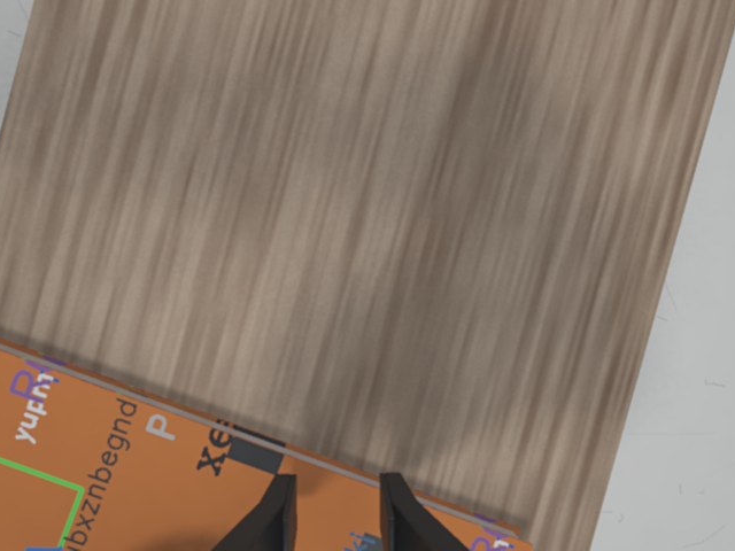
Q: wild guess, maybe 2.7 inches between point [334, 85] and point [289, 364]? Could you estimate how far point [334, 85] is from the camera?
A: The camera depth at point [334, 85] is 6.6 inches.
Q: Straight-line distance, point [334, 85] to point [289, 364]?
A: The vector from point [334, 85] to point [289, 364] has a length of 3.4 inches.
